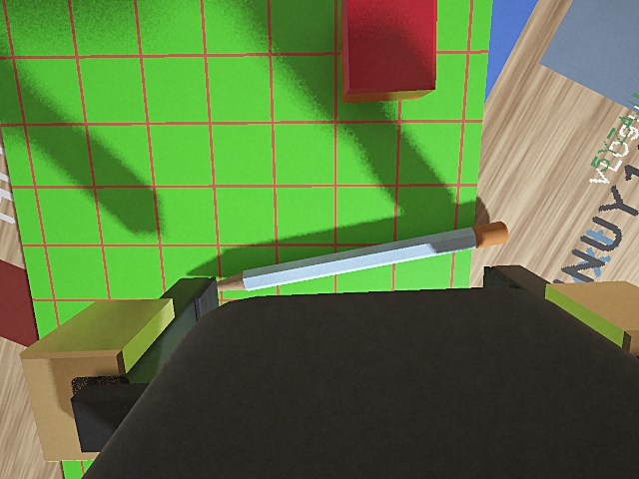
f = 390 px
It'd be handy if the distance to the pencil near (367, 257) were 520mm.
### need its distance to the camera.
170mm.

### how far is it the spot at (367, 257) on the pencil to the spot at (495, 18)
110mm.

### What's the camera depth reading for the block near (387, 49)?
131mm.

